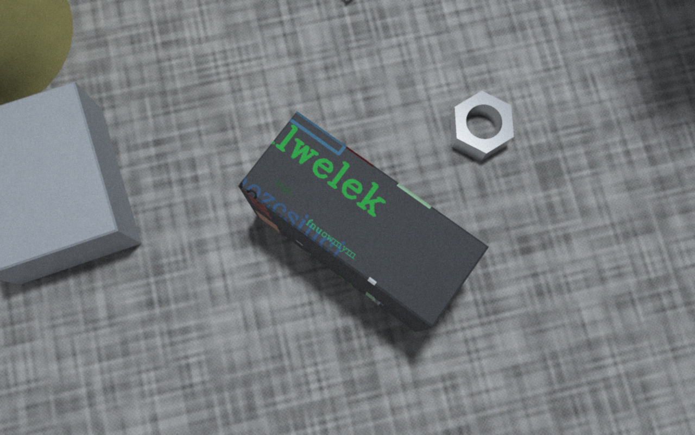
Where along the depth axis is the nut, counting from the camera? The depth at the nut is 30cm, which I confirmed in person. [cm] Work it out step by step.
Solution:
Distance = 30.0 cm, as given
No estimate is needed, so the answer is 30.0 cm.
